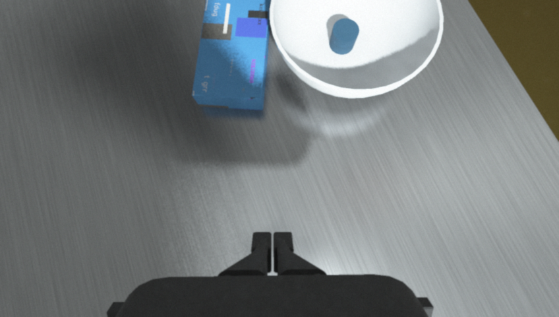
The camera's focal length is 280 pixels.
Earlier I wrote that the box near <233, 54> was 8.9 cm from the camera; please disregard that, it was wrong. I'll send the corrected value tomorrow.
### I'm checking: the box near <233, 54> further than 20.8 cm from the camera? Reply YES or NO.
YES

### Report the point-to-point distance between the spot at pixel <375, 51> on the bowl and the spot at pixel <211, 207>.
about 24.1 cm

